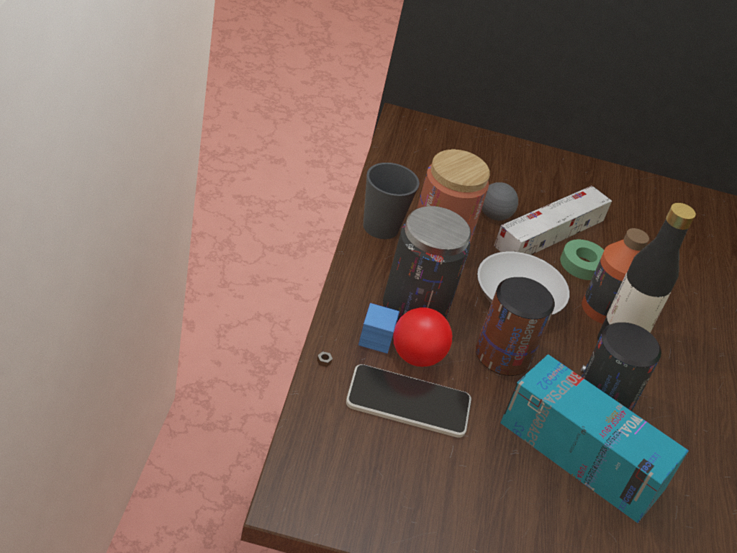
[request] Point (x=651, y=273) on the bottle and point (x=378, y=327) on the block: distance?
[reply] around 34.5 cm
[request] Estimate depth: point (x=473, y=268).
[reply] around 151.5 cm
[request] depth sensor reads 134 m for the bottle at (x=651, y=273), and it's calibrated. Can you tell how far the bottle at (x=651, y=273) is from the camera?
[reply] That 134 m doesn't fit this picture. I'd estimate 134 cm.
